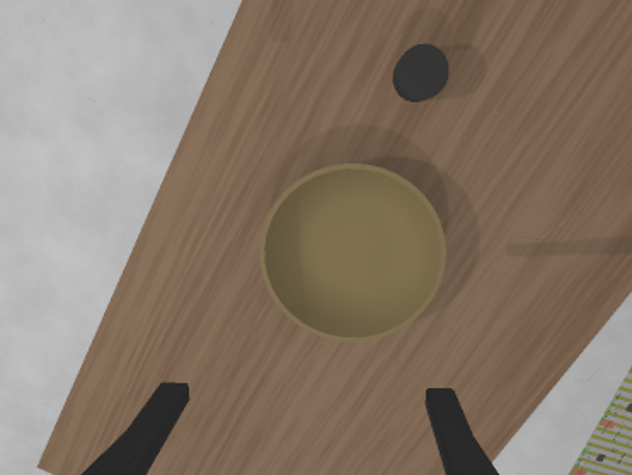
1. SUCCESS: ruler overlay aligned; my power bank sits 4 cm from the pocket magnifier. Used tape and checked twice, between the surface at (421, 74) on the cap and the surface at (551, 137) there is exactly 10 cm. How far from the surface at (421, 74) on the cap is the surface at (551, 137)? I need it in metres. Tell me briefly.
0.1 m
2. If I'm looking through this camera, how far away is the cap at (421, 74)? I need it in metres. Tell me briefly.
0.245 m from the camera.
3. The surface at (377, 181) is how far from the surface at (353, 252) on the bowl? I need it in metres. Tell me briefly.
0.055 m
